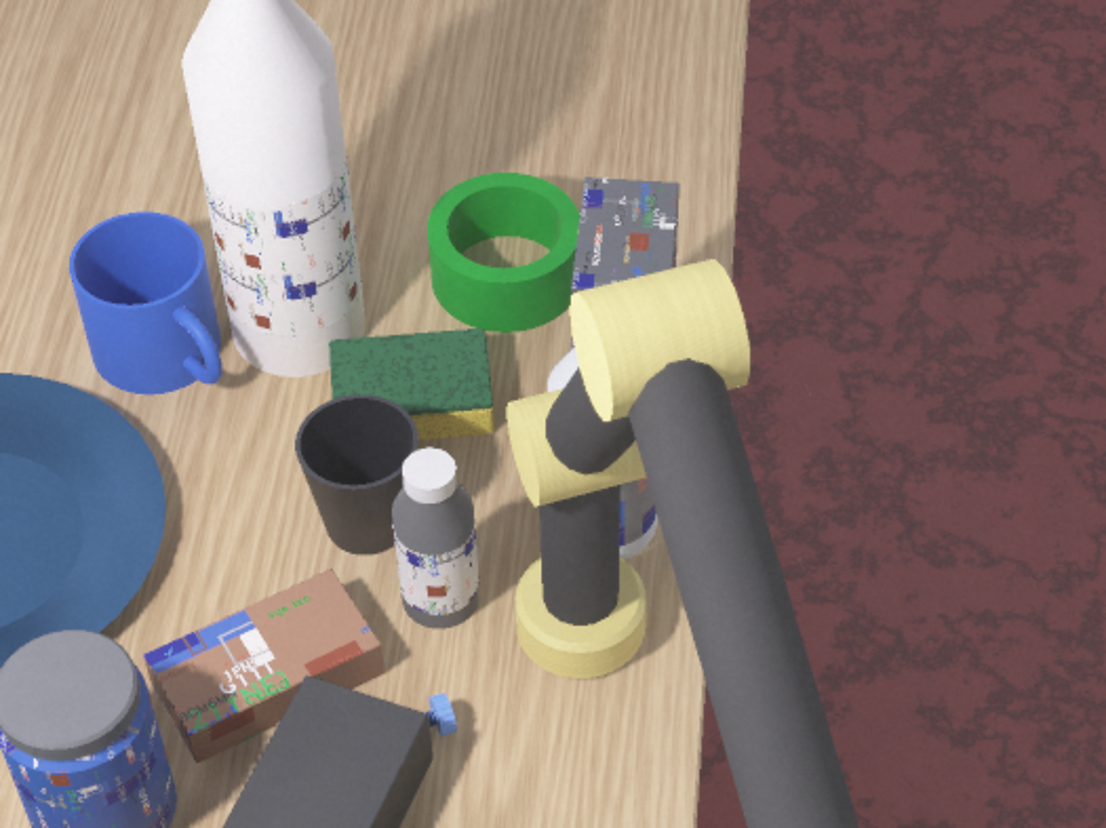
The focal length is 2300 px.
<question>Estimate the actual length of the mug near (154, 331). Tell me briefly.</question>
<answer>The overall length of the mug near (154, 331) works out to 11.7 centimetres.</answer>
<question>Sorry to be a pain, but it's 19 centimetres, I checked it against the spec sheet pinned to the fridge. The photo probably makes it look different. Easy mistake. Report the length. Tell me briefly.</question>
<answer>Along its longest axis, the mug near (154, 331) measures 19 centimetres.</answer>
